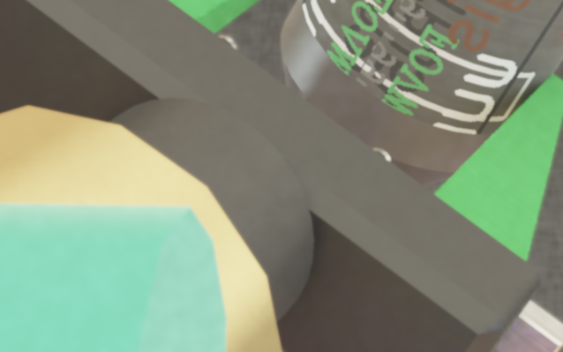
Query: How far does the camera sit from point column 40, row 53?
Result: about 0.382 m
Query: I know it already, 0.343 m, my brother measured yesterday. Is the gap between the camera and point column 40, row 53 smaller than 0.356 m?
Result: yes
